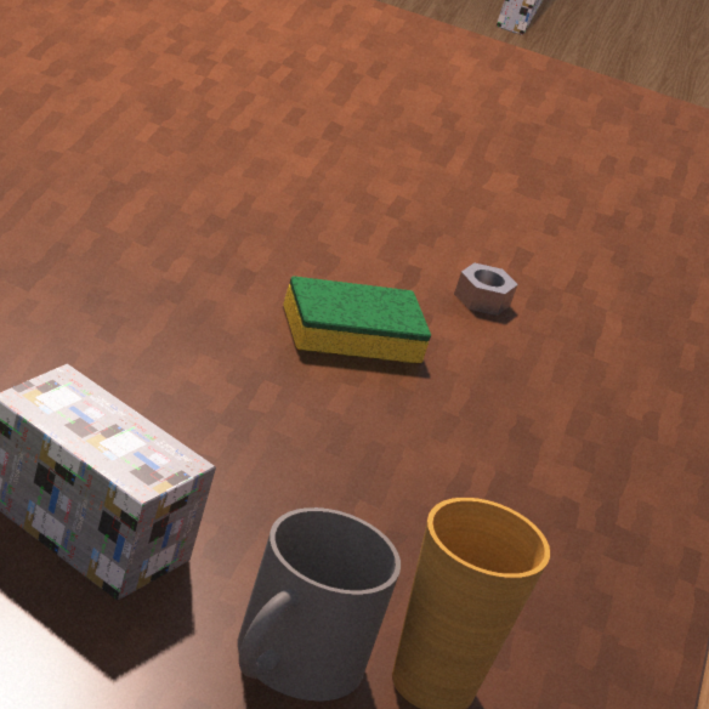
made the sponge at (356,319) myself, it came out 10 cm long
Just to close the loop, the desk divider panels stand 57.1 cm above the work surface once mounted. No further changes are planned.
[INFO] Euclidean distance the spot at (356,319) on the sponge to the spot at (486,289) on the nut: 13.7 cm.
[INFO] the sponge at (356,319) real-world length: 10 cm.
